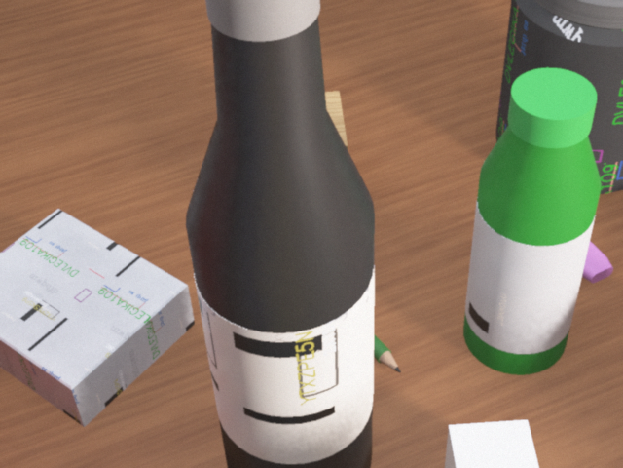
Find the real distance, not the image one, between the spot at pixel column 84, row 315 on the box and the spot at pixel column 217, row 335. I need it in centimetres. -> Around 12.5 centimetres.
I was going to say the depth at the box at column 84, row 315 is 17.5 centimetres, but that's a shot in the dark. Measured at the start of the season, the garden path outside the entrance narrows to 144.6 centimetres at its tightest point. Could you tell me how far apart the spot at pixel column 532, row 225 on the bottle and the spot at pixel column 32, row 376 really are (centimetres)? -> Around 21.8 centimetres.
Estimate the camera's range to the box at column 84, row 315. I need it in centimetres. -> Around 44.8 centimetres.
